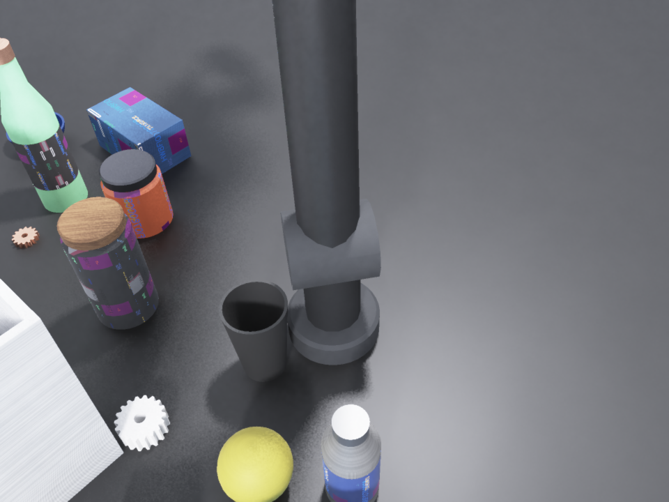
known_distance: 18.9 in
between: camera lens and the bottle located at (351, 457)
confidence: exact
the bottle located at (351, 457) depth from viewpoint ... 18.9 in
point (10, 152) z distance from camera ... 35.4 in
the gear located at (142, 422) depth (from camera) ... 23.2 in
